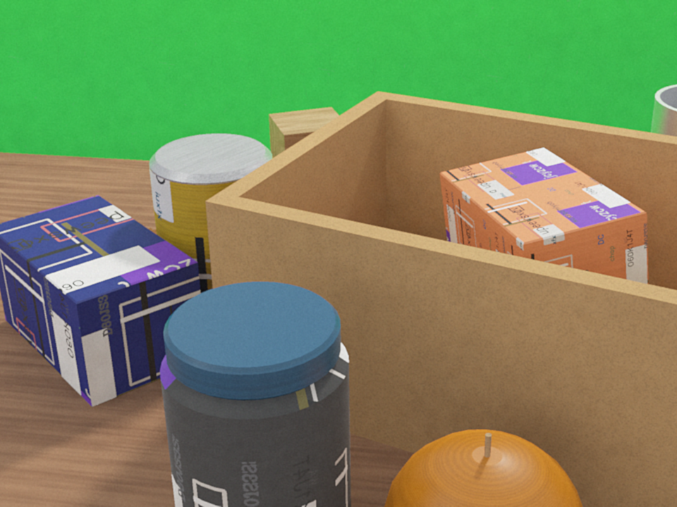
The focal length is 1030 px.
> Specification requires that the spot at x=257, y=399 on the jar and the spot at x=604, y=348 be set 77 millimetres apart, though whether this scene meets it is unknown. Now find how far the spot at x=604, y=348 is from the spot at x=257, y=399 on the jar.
roughly 163 millimetres
